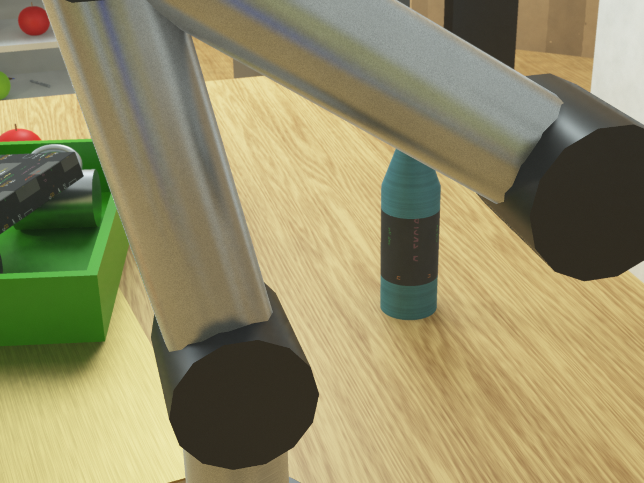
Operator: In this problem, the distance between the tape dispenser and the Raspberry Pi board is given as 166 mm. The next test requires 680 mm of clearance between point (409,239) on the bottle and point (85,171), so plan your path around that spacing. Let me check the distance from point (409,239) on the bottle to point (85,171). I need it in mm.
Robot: 448
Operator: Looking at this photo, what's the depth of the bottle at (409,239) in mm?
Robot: 1049
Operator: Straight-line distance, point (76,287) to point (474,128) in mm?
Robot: 560
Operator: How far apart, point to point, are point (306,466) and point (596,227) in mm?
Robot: 377
